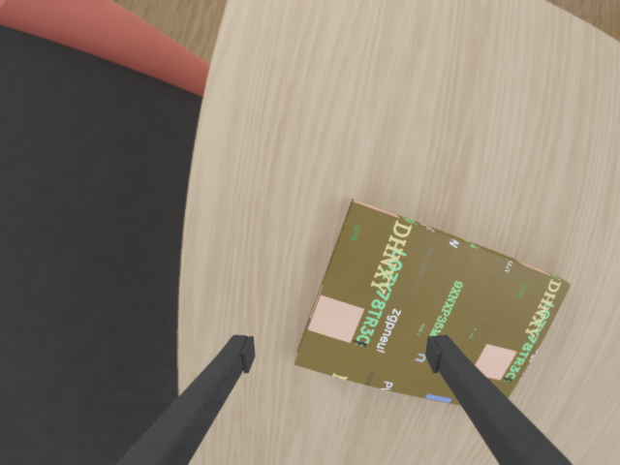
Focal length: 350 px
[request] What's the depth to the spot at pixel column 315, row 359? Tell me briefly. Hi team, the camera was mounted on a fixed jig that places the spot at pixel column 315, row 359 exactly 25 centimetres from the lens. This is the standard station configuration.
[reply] Depth: 25 centimetres.
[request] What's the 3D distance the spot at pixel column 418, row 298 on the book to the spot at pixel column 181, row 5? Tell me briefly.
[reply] I get 131.7 centimetres.
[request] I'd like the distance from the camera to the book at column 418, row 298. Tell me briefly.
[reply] The depth is 23.3 centimetres.
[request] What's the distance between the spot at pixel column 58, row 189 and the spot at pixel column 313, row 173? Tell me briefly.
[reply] 43.7 centimetres
